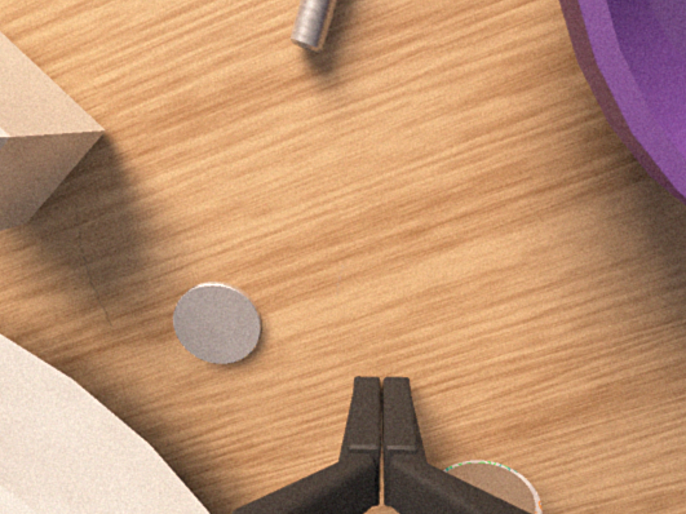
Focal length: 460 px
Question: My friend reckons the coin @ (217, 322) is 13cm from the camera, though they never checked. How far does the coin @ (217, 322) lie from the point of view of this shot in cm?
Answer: About 11 cm.

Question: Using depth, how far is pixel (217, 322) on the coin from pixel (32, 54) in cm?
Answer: About 6.6 cm.

